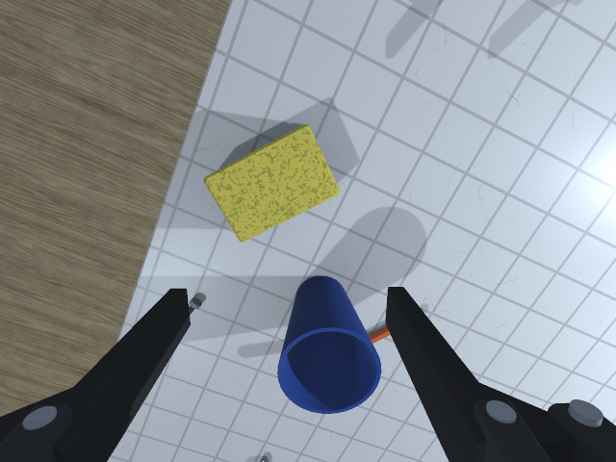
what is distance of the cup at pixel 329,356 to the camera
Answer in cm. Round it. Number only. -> 29
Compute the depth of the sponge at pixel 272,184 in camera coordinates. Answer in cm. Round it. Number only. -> 26
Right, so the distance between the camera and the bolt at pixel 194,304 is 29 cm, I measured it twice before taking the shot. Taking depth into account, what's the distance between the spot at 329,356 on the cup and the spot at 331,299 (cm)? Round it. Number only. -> 5
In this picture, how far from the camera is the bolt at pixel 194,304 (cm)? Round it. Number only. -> 29
